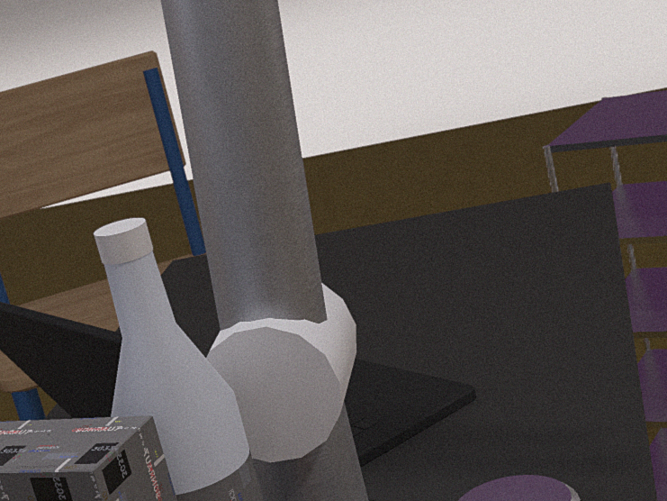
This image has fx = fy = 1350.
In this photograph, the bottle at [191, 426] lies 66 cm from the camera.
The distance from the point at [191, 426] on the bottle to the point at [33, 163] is 154 cm.
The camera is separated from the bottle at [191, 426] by 66 cm.
